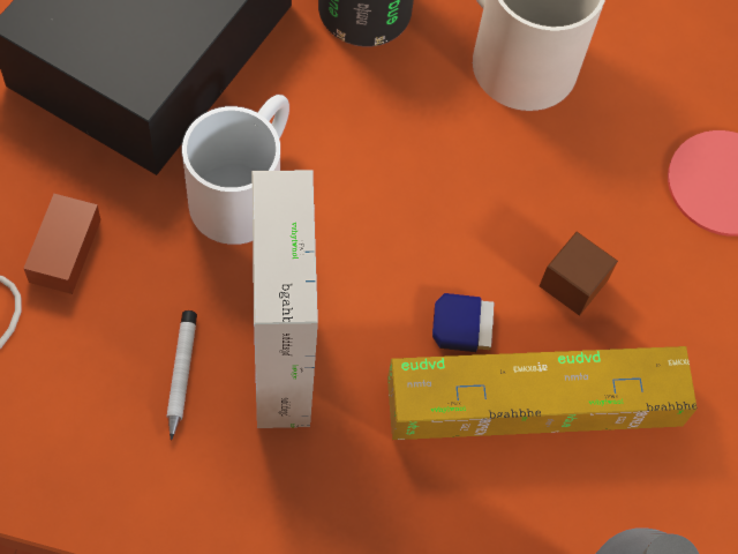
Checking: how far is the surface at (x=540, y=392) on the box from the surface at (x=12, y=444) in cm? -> 35.7 cm
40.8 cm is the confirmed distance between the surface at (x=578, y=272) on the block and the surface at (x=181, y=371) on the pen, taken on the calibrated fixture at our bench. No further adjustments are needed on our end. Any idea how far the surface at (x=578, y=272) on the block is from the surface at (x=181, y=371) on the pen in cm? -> 40.8 cm
